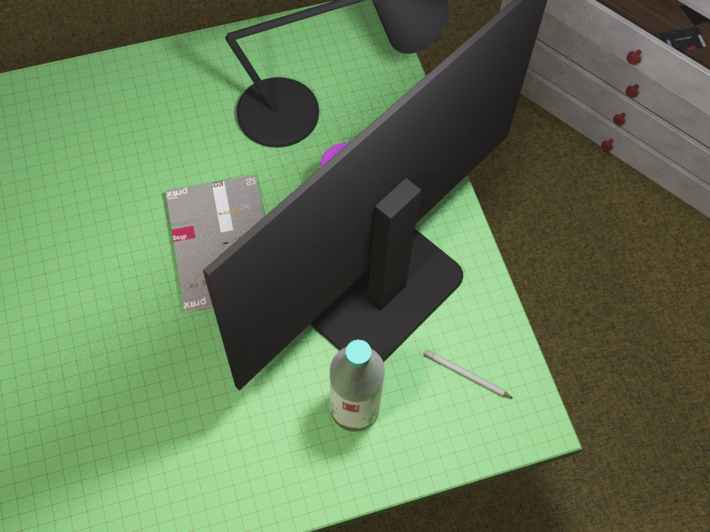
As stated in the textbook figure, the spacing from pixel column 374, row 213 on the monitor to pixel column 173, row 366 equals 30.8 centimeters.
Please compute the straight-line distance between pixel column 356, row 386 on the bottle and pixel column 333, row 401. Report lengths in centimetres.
It comes to 6.7 centimeters.
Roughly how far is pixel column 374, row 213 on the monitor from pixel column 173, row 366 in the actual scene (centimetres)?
The answer is 30.8 centimeters.
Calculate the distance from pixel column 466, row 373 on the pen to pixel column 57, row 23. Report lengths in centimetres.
I get 133.6 centimeters.
